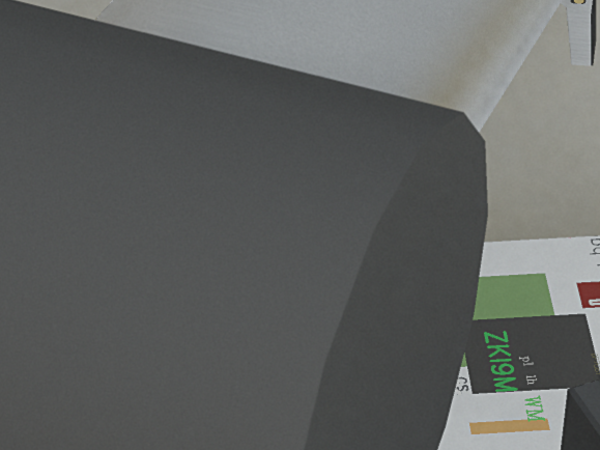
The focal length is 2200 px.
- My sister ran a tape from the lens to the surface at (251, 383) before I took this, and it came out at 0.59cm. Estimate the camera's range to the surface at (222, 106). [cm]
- 39.4cm
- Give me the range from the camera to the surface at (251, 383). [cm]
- Roughly 36.6cm. The 0.59cm figure must have the wrong number or unit.
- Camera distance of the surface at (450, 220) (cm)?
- 42.1cm
